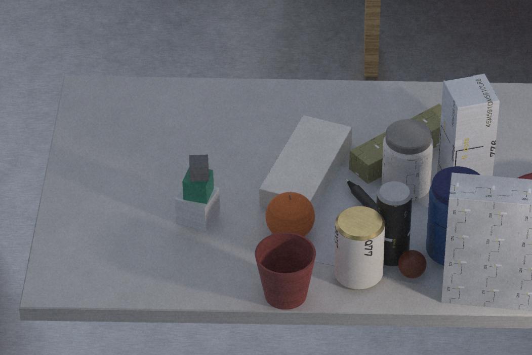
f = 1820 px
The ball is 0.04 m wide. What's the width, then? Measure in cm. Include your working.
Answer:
Real span = 4.0 cm (as stated)
So the width is 4.0 cm.
